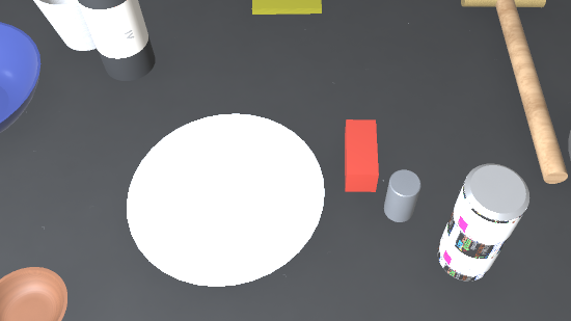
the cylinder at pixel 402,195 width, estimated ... 3cm
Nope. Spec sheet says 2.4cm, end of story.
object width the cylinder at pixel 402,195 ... 2.4cm
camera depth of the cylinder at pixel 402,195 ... 44.9cm
